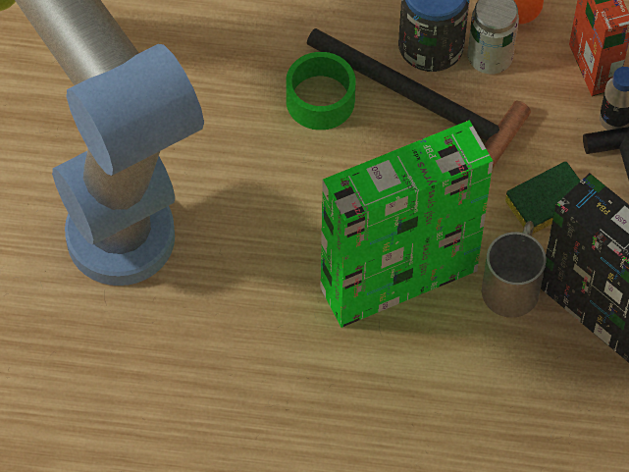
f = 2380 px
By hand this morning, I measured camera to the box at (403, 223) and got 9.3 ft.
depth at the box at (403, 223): 9.3 ft
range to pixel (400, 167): 9.2 ft
